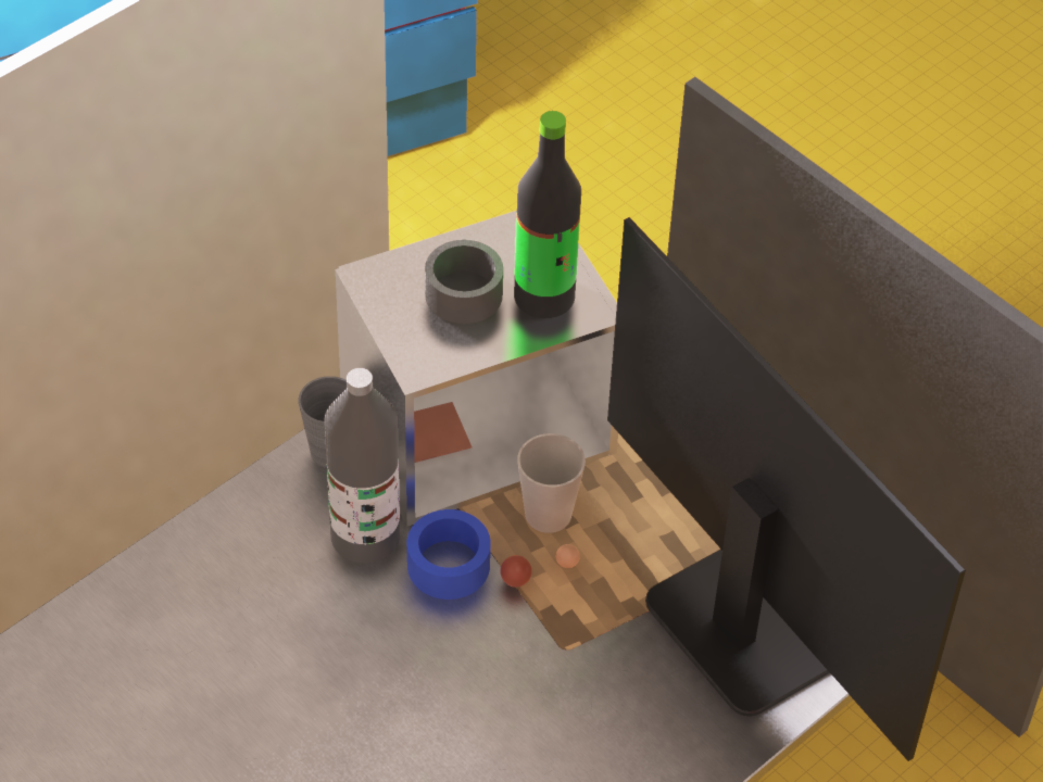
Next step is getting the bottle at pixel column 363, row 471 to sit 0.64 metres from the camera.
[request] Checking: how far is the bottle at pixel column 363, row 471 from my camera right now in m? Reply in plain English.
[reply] Its depth is about 3.01 metres.
